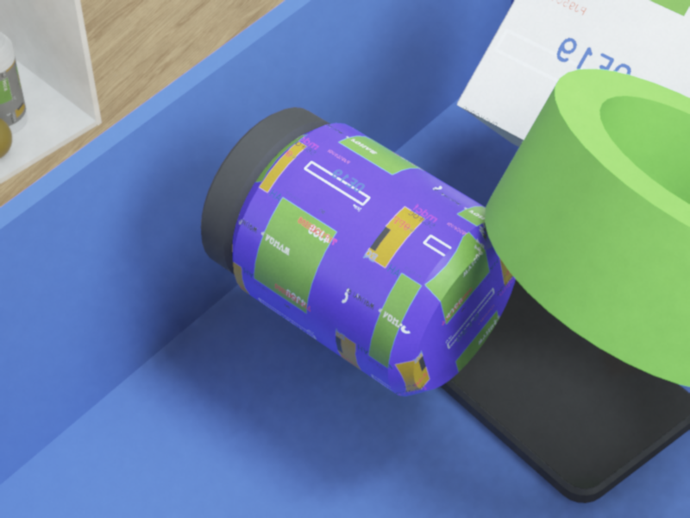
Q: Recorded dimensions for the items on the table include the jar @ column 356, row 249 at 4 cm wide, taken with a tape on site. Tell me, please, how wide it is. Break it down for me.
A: True size = 4.0 cm (your figure)
No estimate is needed, so the answer is 4.0 cm.
